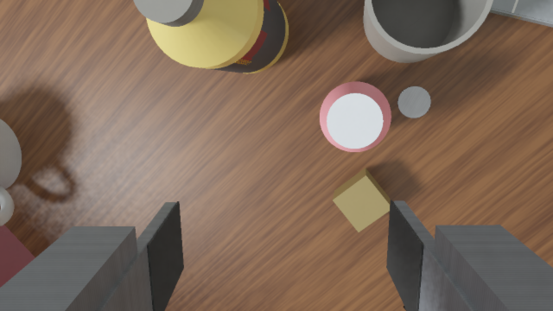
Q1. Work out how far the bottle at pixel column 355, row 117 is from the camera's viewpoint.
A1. It's about 23.1cm away.

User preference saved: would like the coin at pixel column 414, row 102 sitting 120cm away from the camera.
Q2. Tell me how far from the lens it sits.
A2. It's roughly 32.2cm from the lens.

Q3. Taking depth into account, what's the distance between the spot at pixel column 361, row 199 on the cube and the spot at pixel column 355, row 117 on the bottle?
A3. About 9.9cm apart.

